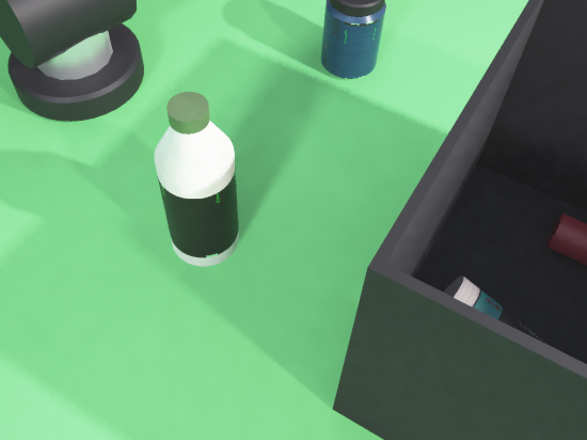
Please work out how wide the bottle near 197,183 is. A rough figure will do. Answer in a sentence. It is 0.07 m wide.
Measured across, the bottle near 197,183 comes to 0.07 m.

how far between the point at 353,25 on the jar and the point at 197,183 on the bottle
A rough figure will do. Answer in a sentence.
In the real scene, the point at 353,25 on the jar and the point at 197,183 on the bottle are separated by 0.33 m, point to point.

